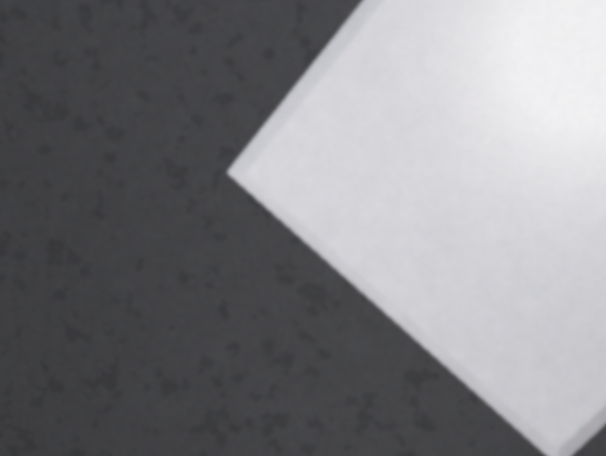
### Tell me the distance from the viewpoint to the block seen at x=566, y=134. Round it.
0.05 meters

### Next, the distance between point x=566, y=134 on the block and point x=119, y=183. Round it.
0.04 meters

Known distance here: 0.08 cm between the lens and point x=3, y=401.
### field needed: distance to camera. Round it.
Roughly 0.08 meters. The 0.08 cm figure must have the wrong number or unit.

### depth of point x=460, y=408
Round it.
0.08 meters

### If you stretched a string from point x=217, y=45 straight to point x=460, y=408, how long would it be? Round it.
0.03 meters

